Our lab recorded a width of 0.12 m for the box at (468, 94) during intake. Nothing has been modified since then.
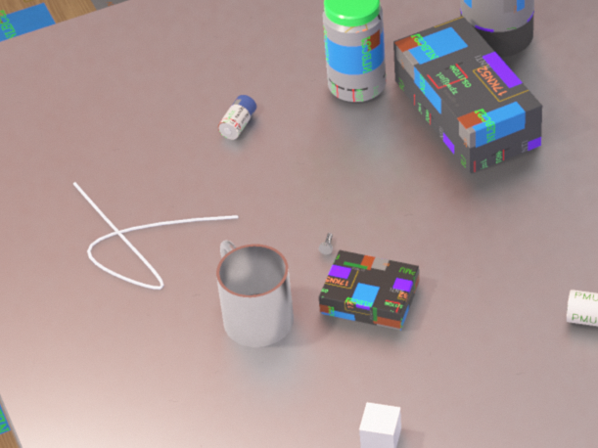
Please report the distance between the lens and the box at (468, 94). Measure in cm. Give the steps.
Actual size ≈ 12.0 cm (from the question)
Endpoints: (430, 123), (504, 63)
Size in the image = √((504 − 430)² + (123 − 63)²) = 95 px
Focal length ≈ 1800 px
Distance = focal length × actual size / size in the image = 1800 × 12.0 / 95 = 227.4 cm
